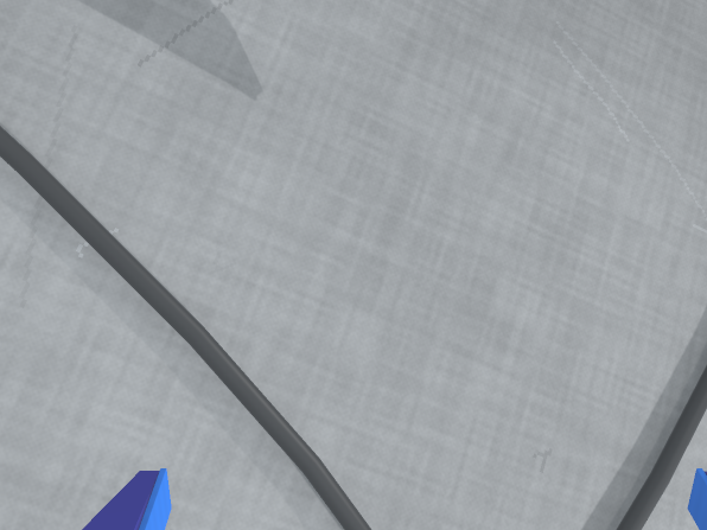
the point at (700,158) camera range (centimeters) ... 17.8
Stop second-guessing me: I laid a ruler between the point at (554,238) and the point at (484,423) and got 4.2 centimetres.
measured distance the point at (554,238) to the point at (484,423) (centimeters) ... 4.2
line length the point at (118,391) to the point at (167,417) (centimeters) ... 0.9
